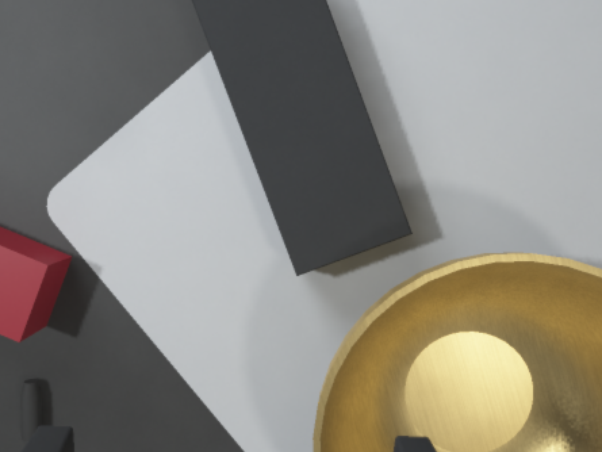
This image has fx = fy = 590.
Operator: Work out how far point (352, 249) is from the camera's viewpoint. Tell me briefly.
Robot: It's roughly 27.2 cm from the lens.
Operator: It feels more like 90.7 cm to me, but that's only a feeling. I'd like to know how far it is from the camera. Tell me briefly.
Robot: Looks like 27.2 cm.
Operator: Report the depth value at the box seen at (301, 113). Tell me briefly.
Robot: Roughly 26.7 cm from the viewpoint.
